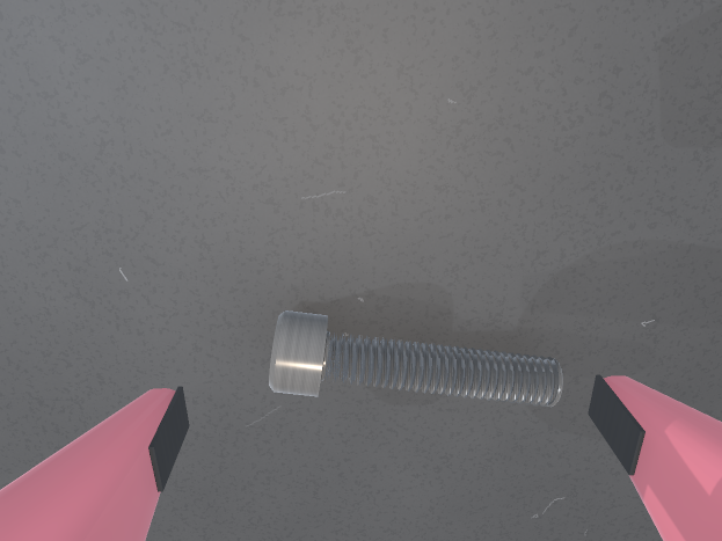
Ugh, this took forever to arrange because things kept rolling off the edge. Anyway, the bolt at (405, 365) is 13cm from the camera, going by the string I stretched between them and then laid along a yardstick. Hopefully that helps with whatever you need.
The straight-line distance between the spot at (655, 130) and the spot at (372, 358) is 9cm.
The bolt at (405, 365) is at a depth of 13cm.
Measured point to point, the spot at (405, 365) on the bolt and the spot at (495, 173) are 5cm apart.
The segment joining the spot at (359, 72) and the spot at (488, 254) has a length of 6cm.
